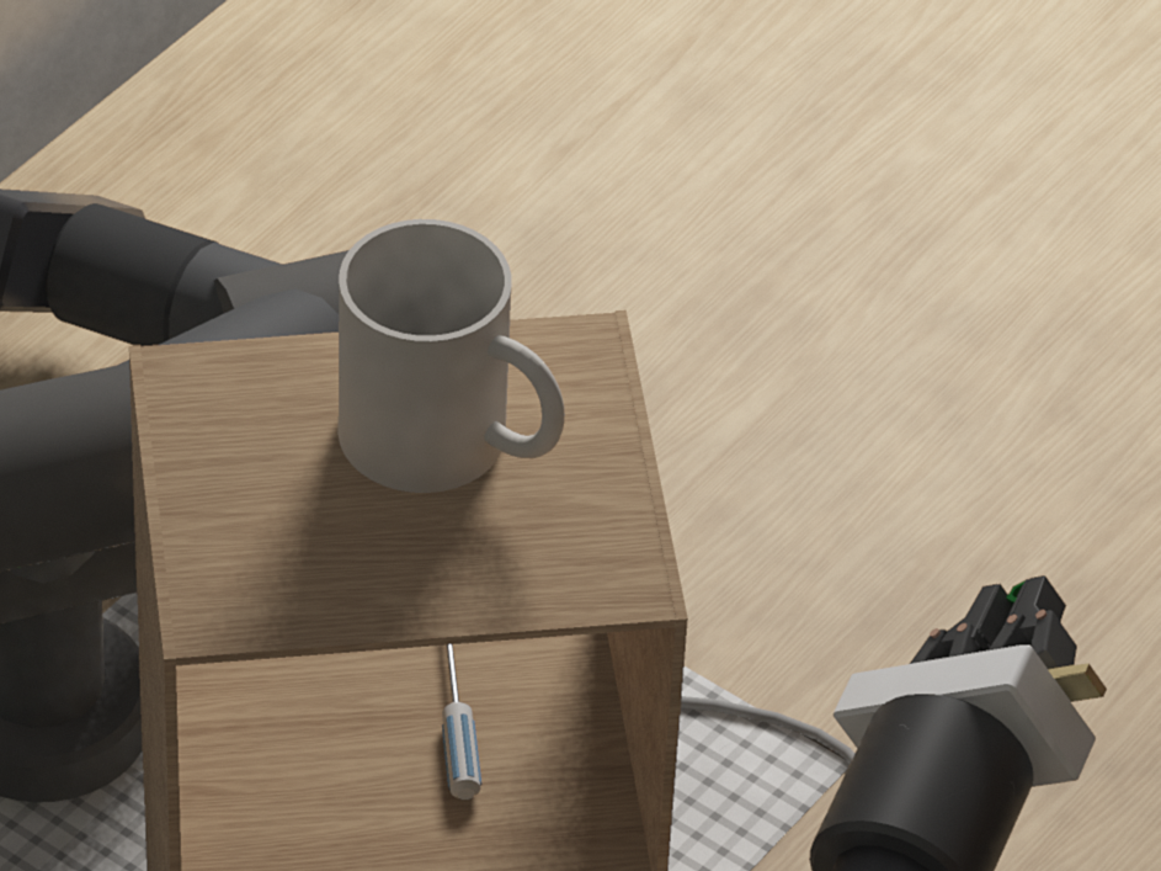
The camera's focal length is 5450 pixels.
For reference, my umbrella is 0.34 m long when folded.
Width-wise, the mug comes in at 0.08 m.
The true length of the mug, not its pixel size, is 0.12 m.
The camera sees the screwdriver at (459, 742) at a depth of 2.52 m.
